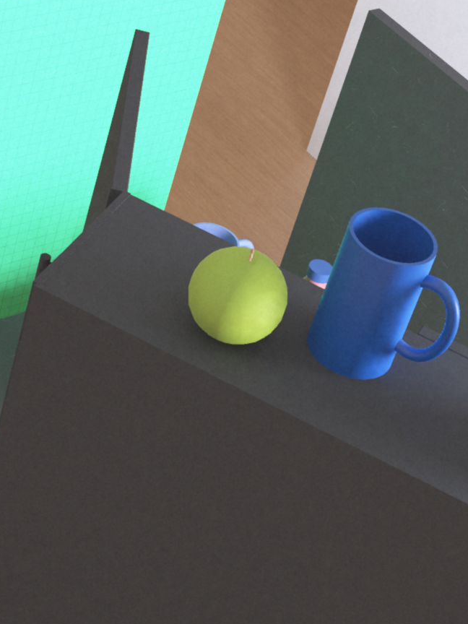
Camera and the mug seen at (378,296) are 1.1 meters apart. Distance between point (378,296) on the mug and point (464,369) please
0.11 meters.
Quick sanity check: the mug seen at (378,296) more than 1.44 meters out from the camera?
No.
